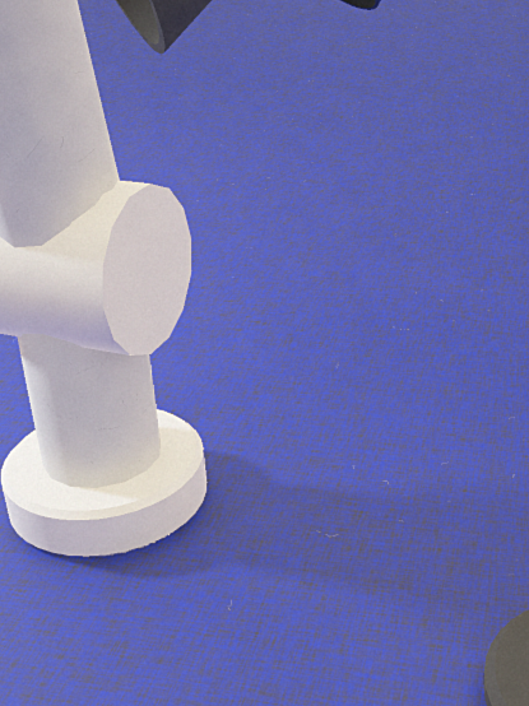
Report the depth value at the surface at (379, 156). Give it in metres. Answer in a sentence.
The distance from the camera to the surface at (379, 156) is 1.307 m.
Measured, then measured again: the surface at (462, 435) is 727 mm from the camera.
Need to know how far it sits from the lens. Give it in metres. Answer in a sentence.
Measured from the camera, the surface at (462, 435) is 0.727 m away.
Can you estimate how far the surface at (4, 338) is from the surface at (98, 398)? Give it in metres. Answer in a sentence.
Between the surface at (98, 398) and the surface at (4, 338), the distance is 0.326 m.
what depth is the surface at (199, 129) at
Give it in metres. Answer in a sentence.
The z-distance from the camera to the surface at (199, 129) is 1.458 m.
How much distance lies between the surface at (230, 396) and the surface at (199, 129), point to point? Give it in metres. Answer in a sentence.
The distance from the surface at (230, 396) to the surface at (199, 129) is 0.751 m.
